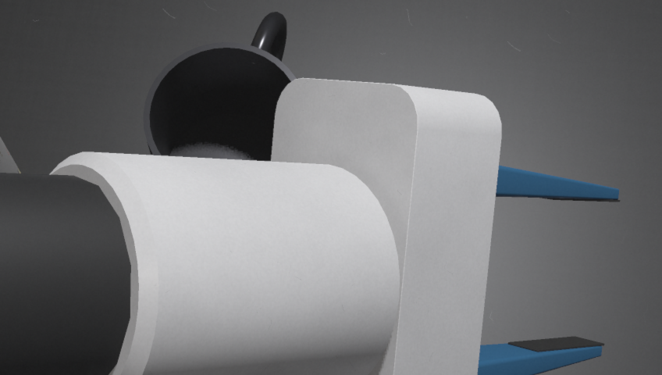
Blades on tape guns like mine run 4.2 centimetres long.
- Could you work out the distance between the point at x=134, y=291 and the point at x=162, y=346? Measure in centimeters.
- Roughly 1.3 centimetres.
